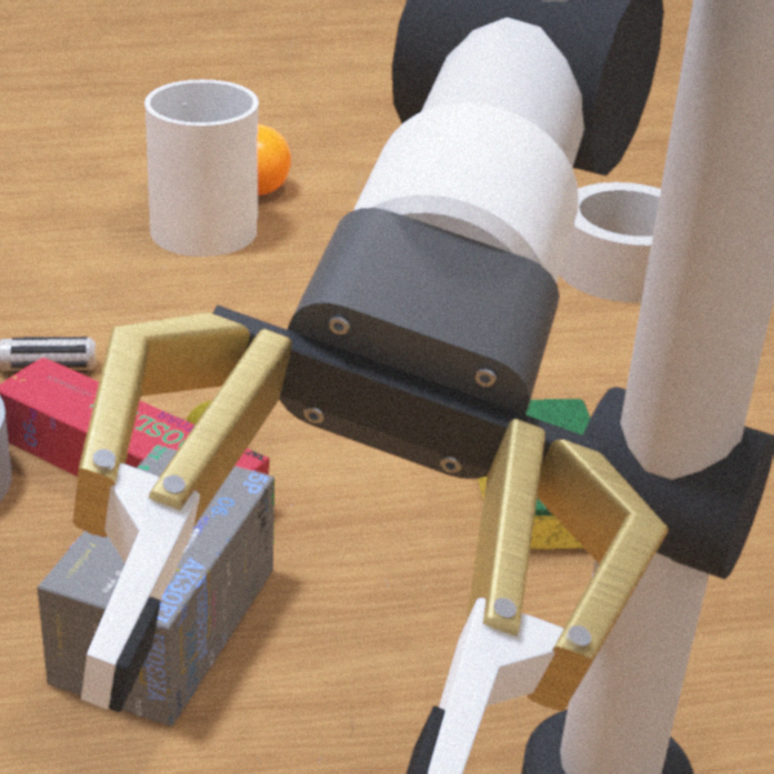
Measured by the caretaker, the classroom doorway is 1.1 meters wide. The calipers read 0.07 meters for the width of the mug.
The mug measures 0.07 meters across.
